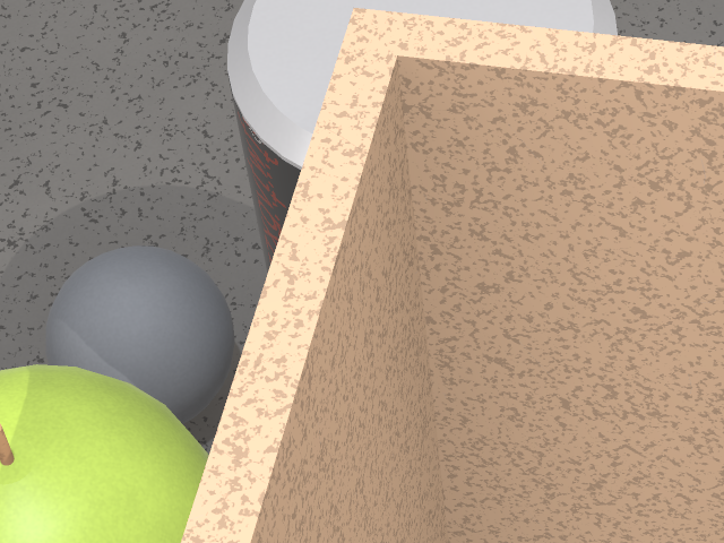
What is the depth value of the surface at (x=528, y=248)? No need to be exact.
31 cm

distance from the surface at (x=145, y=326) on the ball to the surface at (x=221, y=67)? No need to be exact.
11 cm

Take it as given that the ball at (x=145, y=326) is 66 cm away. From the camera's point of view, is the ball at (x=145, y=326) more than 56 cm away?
Yes

